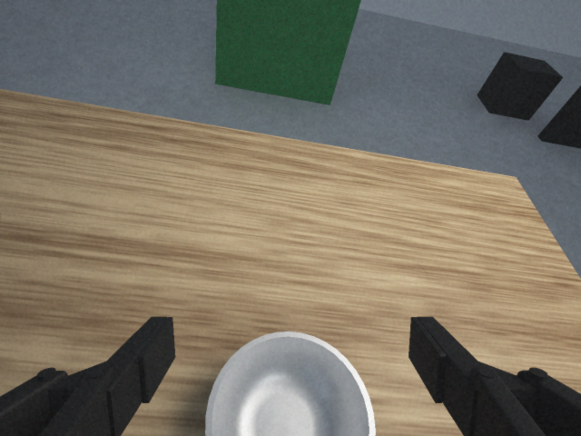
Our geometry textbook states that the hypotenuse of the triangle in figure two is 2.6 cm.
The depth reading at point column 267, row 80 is 222.6 cm.
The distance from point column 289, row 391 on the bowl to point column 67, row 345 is 13 cm.
